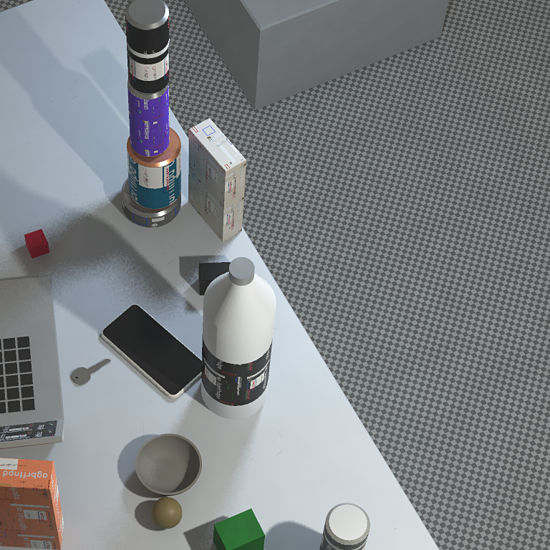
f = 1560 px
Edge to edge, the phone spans 7 centimetres.
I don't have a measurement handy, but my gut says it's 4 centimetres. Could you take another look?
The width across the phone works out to 7 centimetres.
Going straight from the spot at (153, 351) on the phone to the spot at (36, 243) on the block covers 23 centimetres.
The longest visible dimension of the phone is 14 centimetres.
